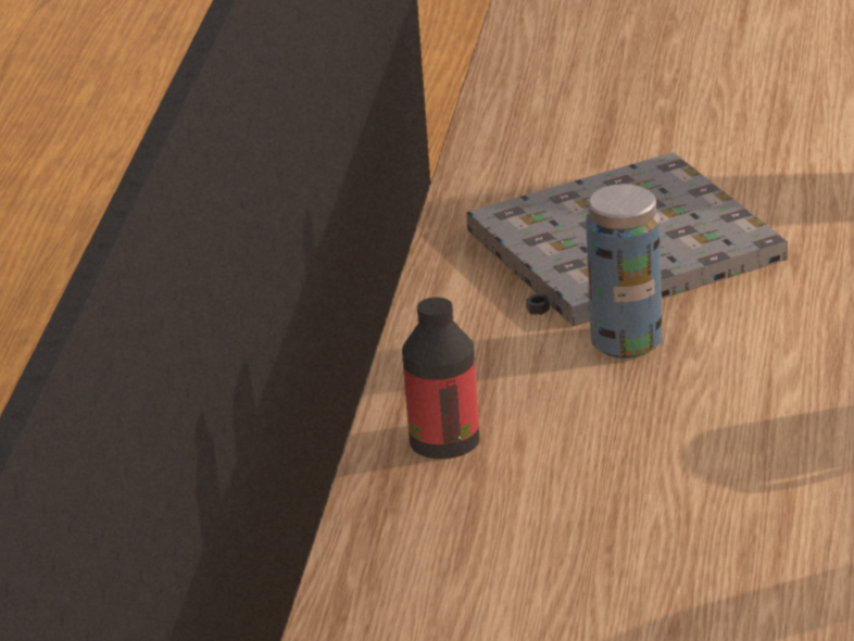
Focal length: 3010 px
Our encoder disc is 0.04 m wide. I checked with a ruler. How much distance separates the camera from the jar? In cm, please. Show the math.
Real size ≈ 6.4 cm
Opposite edges: (587, 272), (660, 269)
Size in pixels = sqrt((660 - 587)^2 + (272 - 269)^2) = 73 px
Distance from the camera = focal length * real size / size in pixels = 3010 * 6.4 / 73 = 263.9 cm
